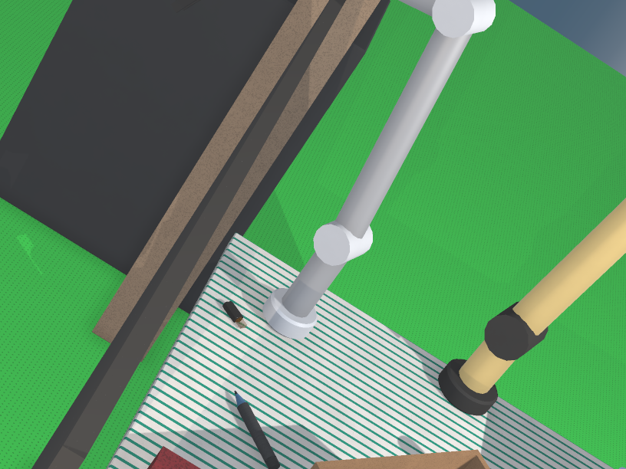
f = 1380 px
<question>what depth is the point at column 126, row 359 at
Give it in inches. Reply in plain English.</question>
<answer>The depth is 46.3 in.</answer>
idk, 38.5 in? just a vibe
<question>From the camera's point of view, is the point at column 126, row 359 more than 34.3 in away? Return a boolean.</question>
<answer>true</answer>
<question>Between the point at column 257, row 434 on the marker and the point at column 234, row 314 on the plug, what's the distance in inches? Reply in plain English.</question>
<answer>The distance is about 9.7 in.</answer>
